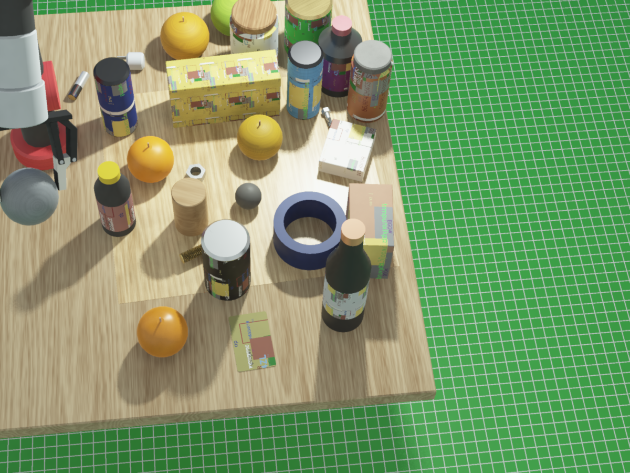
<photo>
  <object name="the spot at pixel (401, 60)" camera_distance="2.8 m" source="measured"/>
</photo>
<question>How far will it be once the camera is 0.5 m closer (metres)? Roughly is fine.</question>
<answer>2.3 m.</answer>
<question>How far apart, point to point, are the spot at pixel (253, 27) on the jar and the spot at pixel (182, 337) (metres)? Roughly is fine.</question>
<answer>0.5 m.</answer>
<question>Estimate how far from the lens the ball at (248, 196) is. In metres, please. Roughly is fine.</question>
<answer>1.7 m.</answer>
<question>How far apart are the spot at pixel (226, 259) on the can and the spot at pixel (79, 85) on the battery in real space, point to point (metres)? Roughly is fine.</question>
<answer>0.5 m.</answer>
